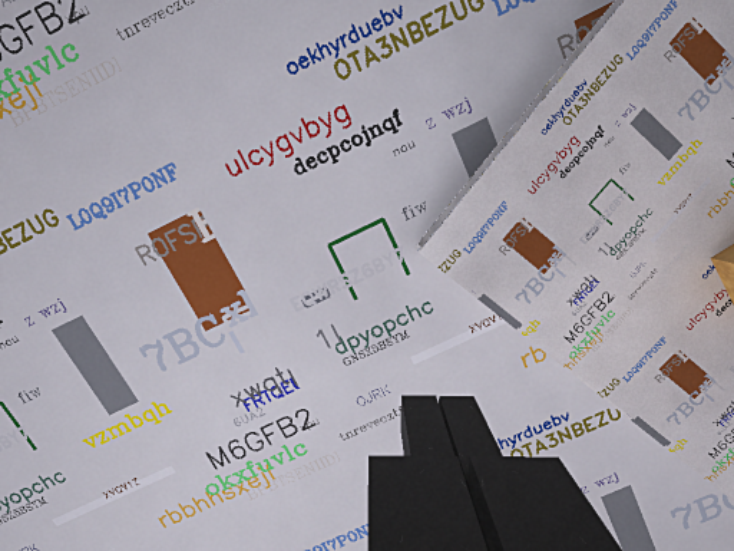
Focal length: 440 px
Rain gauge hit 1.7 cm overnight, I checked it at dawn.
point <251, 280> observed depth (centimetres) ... 16.7
